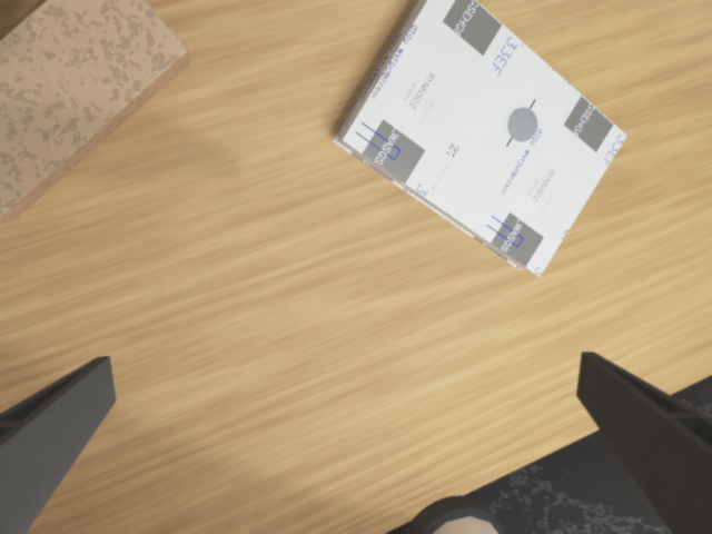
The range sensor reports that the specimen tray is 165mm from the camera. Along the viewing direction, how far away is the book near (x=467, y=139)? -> 355mm.
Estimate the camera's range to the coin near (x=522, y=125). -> 362mm.
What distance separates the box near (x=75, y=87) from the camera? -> 269mm.
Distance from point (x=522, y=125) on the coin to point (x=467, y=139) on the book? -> 41mm.
